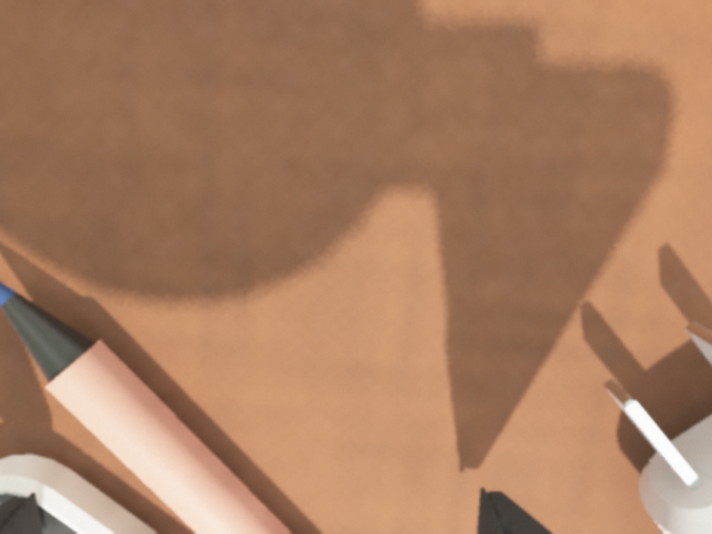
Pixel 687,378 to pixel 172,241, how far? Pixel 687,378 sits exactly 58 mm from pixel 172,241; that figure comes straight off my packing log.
The answer is 58 mm.
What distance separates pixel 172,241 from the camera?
The camera is 56 mm from pixel 172,241.
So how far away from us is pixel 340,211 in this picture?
56 mm.
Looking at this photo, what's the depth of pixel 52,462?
Depth: 62 mm.
